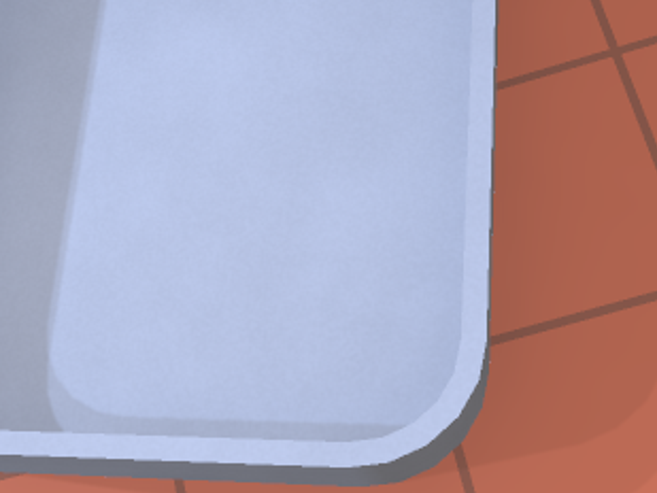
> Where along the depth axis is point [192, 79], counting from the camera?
8 inches.
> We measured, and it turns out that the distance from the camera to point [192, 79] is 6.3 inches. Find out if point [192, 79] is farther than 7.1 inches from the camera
No.
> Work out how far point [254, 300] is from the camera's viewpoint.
5.7 inches.
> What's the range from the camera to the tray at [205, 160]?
6.1 inches.
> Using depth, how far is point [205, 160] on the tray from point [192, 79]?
0.5 inches.
